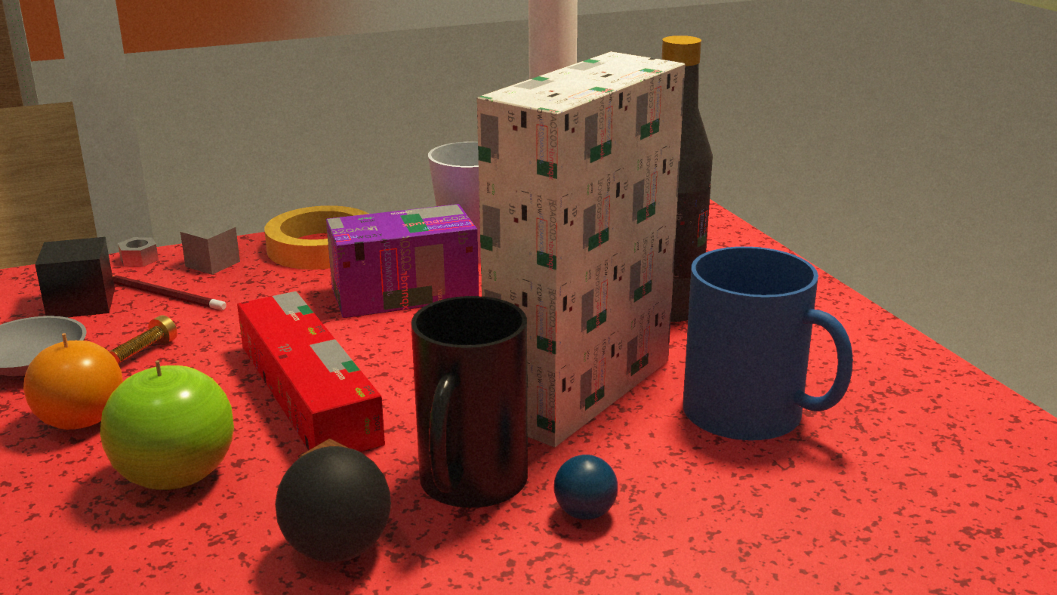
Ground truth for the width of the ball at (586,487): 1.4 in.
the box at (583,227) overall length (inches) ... 9.5
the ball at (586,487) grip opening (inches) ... 1.4
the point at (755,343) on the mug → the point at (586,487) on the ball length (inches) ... 5.8
